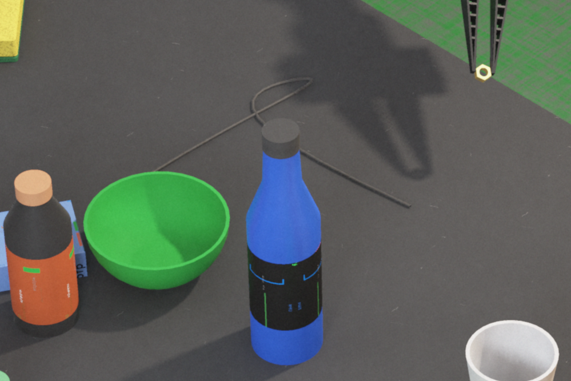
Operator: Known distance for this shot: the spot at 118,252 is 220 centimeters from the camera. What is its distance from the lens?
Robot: 220 centimeters
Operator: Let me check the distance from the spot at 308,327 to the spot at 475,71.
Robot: 24 centimeters
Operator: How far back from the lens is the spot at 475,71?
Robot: 222 centimeters
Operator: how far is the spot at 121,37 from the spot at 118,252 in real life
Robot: 25 centimeters
